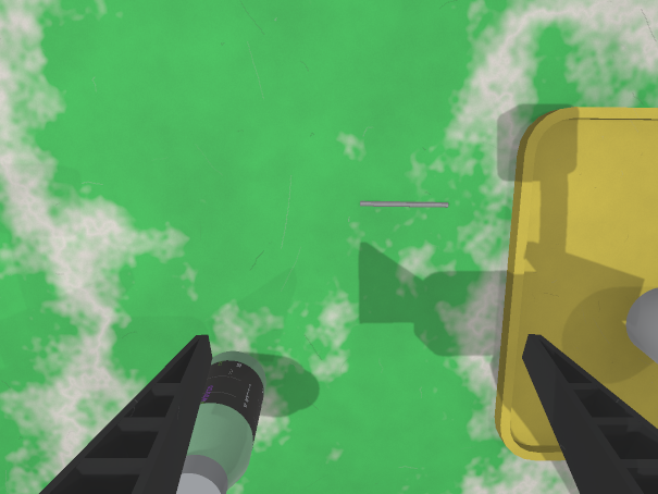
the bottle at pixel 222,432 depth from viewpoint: 23 cm
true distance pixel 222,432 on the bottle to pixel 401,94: 22 cm
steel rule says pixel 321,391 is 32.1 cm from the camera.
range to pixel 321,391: 32.1 cm
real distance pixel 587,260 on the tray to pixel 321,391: 20.1 cm
